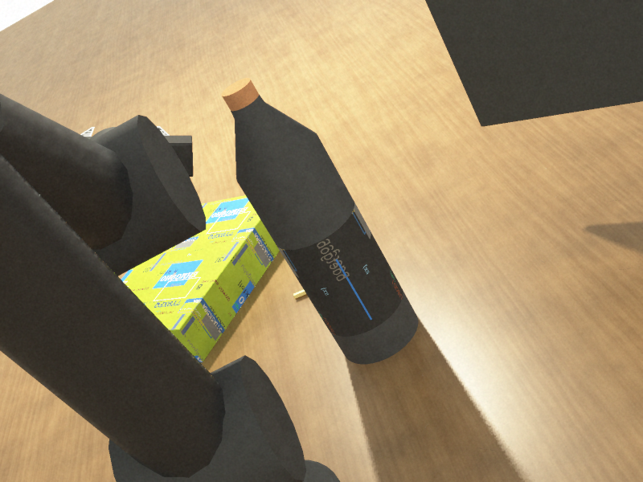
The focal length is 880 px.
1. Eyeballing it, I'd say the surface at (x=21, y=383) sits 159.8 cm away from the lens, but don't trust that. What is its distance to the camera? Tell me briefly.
The distance between the lens and the surface at (x=21, y=383) is 124.5 cm.
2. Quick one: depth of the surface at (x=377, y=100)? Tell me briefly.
The z-distance from the camera to the surface at (x=377, y=100) is 147.3 cm.
